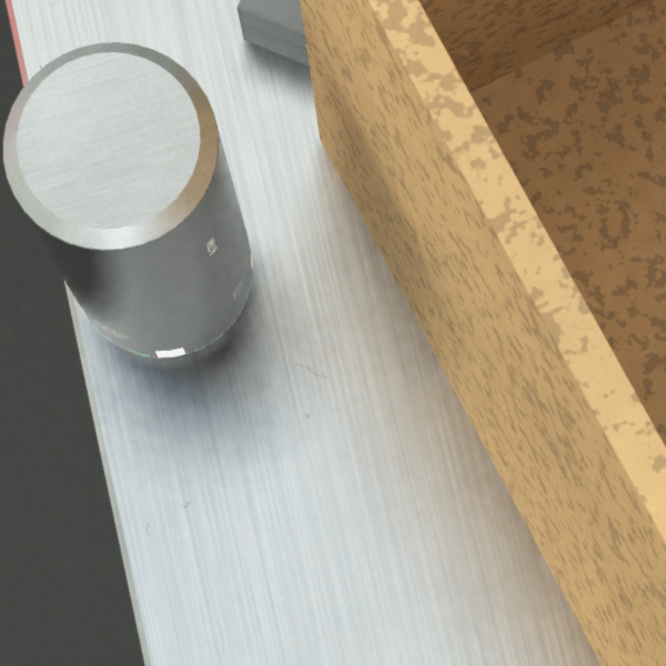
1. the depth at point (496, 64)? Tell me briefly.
Depth: 72.5 centimetres.
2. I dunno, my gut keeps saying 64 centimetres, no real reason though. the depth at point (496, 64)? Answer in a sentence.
Point (496, 64) sits about 72.5 centimetres away.
